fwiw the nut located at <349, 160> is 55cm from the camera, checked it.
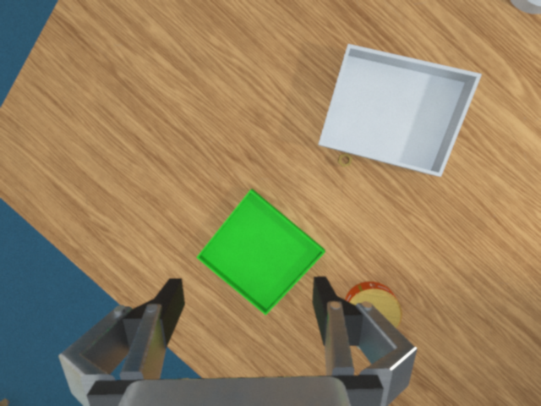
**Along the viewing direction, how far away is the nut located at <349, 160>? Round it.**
55cm

